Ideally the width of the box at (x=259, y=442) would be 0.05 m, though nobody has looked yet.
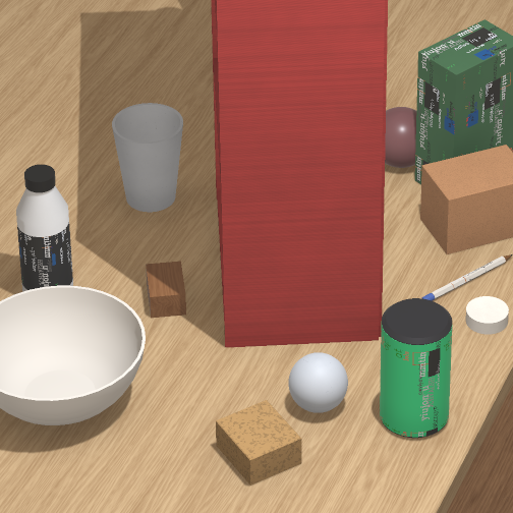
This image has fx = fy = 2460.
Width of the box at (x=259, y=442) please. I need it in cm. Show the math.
Distance from the camera ≈ 228.7 cm
Endpoints: (226, 456), (291, 427)
Size in pixels = √((291 − 226)² + (456 − 427)²) = 71 px
True size = distance from the camera × size in pixels / focal length = 228.7 × 71 / 2460 = 6.6 cm
